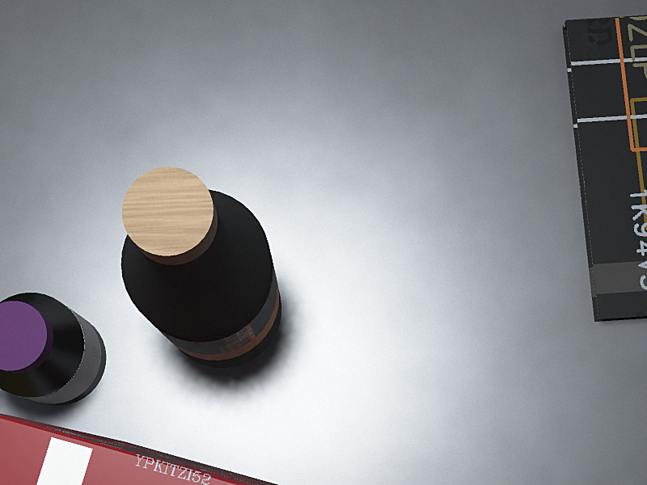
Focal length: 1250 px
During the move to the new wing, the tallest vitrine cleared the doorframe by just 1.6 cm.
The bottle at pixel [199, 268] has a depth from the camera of 44 cm.
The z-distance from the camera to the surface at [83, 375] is 59 cm.
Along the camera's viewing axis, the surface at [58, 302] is 56 cm out.
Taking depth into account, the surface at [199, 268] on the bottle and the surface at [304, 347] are 20 cm apart.
